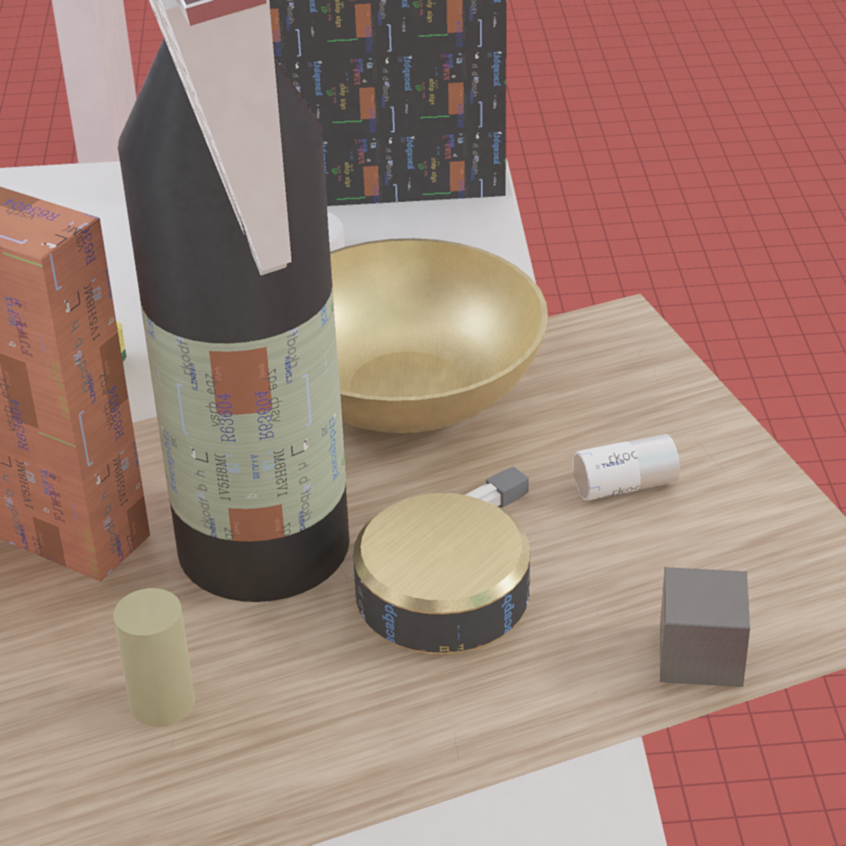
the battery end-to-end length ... 54mm
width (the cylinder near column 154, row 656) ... 29mm
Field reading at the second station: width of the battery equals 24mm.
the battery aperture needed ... 24mm
